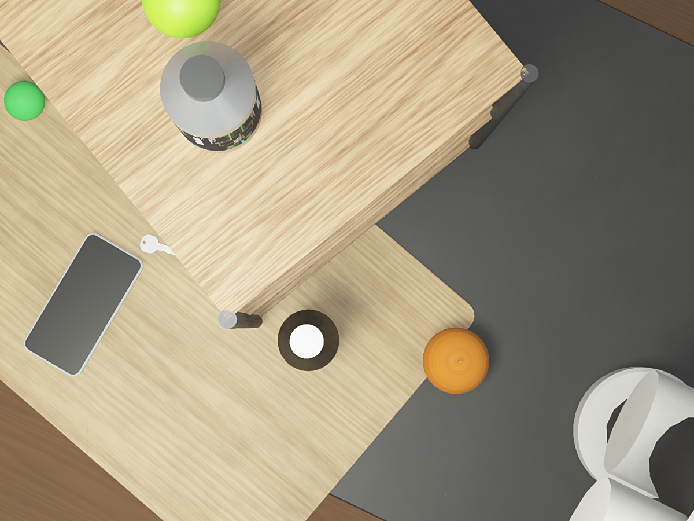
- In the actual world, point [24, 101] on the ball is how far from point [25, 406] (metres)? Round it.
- 0.85 m
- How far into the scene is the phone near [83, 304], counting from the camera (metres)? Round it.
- 1.39 m
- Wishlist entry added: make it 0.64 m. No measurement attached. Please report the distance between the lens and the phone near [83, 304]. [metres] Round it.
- 1.39 m
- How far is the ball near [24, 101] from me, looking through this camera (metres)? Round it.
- 1.37 m
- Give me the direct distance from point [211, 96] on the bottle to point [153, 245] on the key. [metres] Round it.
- 0.54 m
